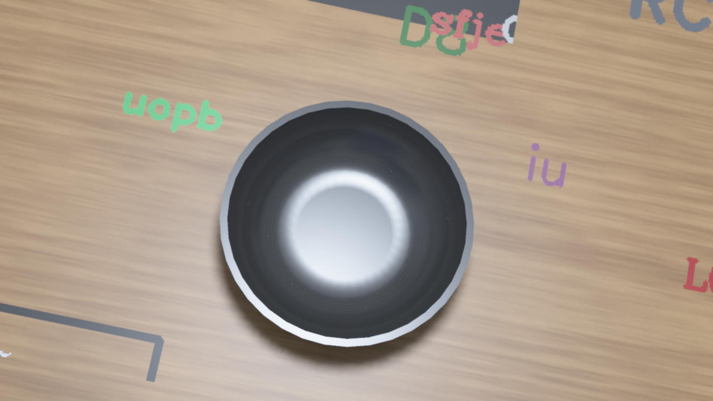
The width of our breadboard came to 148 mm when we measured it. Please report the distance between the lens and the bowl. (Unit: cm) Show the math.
Actual size: about 10.3 cm
Edge pixels: (224, 188), (468, 258)
Apparent size = sqrt((468 - 224)^2 + (258 - 188)^2) = 254 px
Focal length: about 1520 px
Distance = focal length * actual size / apparent size = 1520 * 10.3 / 254 = 61.6 cm
